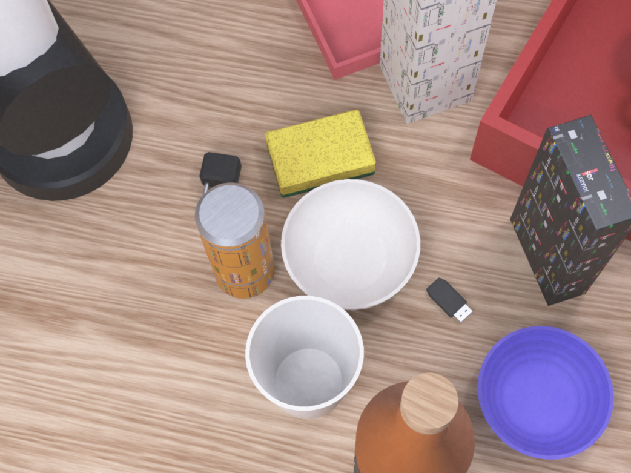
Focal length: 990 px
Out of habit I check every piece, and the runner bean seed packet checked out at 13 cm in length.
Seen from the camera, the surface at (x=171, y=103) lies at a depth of 93.9 cm.
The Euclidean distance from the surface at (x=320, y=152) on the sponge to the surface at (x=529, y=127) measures 19.8 cm.
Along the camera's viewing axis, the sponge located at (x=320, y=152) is 88.7 cm out.
